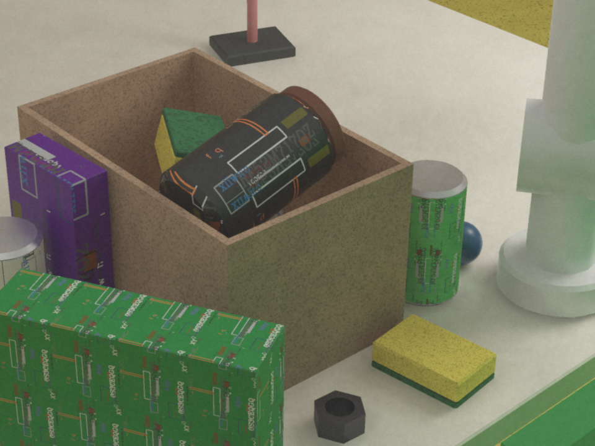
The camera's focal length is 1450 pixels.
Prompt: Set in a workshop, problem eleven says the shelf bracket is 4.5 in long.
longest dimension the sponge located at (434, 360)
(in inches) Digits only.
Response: 3.8

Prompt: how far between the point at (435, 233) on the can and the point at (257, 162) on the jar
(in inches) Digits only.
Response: 8.2

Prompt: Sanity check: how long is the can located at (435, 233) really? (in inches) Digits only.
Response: 5.2

